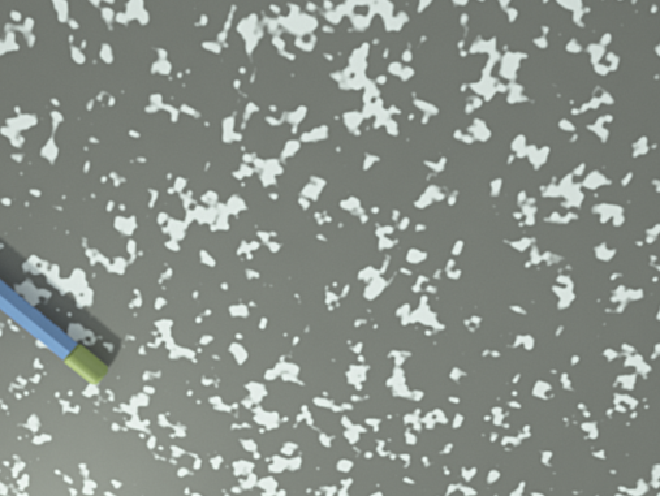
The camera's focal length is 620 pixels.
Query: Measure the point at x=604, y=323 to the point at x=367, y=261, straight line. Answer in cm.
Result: 8.2 centimetres.
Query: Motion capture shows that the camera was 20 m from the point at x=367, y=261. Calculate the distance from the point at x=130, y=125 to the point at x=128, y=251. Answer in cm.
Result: 4.1 centimetres.
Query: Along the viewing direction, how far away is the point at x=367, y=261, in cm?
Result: Roughly 20.5 centimetres. The 20 m figure must have the wrong number or unit.
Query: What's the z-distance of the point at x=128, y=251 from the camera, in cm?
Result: 20.4 centimetres.
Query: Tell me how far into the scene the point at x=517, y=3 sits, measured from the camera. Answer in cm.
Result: 18 centimetres.
